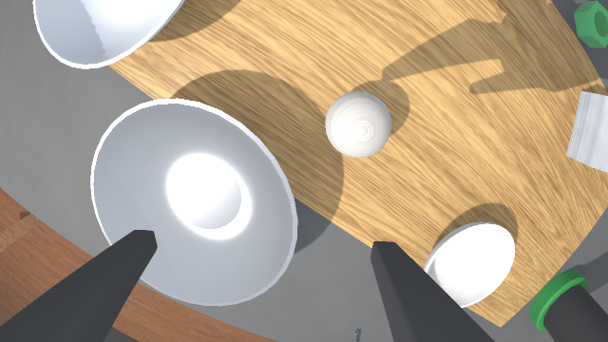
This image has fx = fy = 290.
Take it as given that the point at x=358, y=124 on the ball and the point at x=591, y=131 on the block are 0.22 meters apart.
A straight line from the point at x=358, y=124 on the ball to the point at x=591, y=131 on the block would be 0.22 meters long.
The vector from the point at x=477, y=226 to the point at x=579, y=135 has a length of 0.14 meters.
